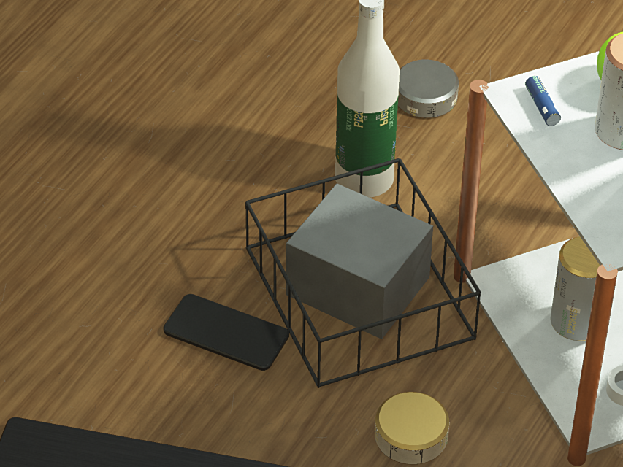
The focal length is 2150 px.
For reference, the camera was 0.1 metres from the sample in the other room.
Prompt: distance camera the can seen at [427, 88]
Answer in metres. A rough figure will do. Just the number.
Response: 2.8

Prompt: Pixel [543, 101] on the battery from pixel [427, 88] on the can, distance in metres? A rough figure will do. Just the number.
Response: 0.5

